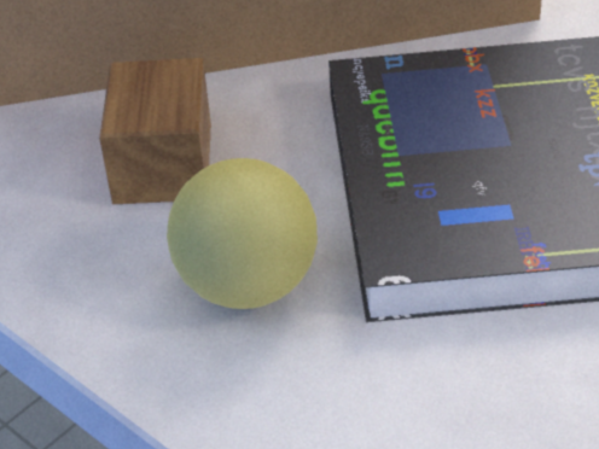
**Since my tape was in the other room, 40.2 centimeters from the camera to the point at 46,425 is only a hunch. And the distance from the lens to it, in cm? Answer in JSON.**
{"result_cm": 146}

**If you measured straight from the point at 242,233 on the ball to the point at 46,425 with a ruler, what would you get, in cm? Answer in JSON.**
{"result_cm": 103.4}

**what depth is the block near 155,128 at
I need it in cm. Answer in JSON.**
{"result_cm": 54.1}

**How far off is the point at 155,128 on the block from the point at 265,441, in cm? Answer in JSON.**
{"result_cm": 14}

